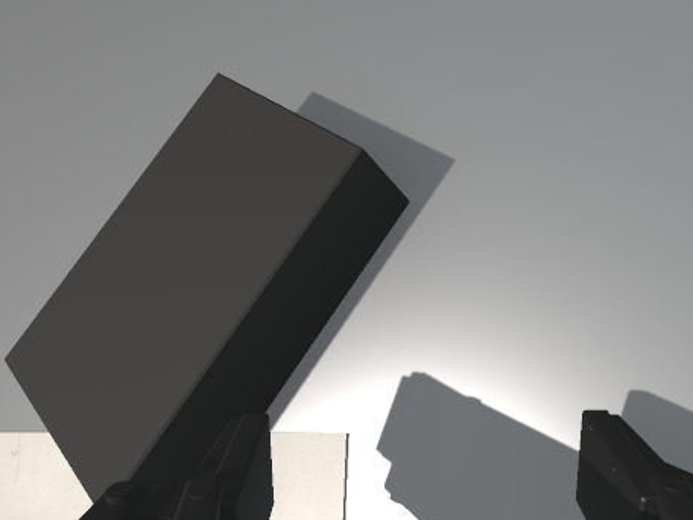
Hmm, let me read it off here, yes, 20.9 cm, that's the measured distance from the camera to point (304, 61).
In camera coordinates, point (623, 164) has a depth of 14 cm.
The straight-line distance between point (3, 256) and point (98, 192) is 5.7 cm.
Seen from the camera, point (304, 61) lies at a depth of 20.9 cm.
